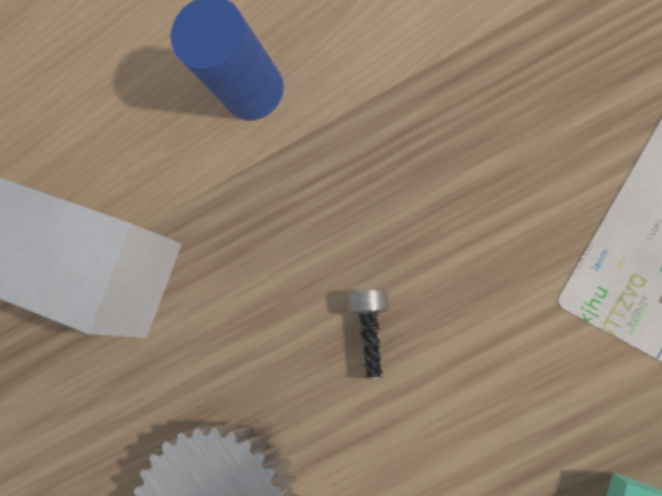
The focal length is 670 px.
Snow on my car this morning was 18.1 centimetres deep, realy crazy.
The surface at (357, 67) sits 26.7 centimetres from the camera.
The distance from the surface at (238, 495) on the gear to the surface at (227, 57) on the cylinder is 14.8 centimetres.
